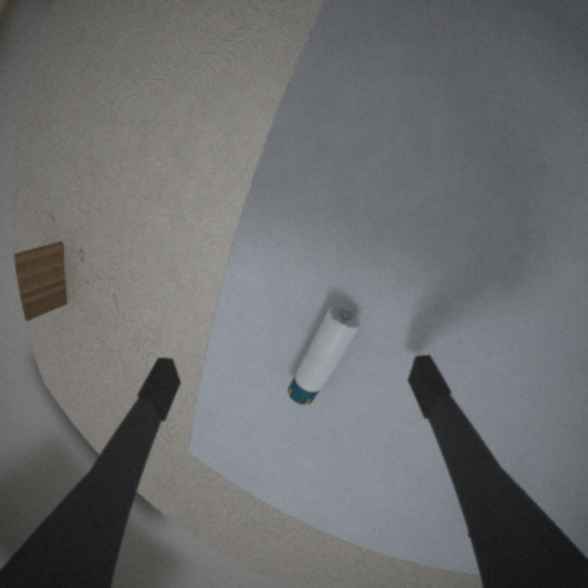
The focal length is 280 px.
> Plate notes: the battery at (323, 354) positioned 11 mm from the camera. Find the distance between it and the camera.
Roughly 11.2 cm. The 11 mm figure must have the wrong number or unit.
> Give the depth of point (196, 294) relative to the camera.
Roughly 103.5 cm.
